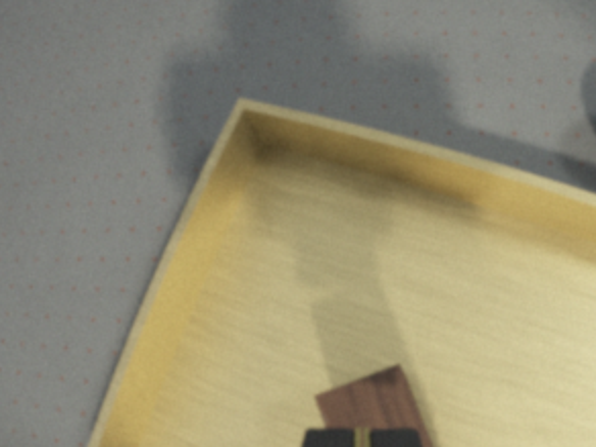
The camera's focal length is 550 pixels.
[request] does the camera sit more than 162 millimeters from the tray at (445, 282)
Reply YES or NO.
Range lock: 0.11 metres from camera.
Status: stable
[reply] NO.
